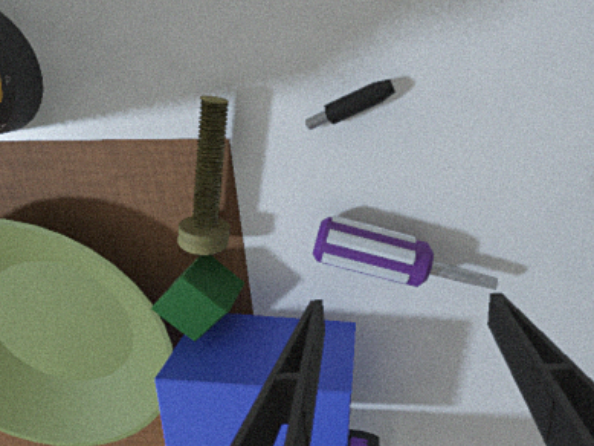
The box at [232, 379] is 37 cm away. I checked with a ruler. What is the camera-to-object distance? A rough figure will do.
37 cm

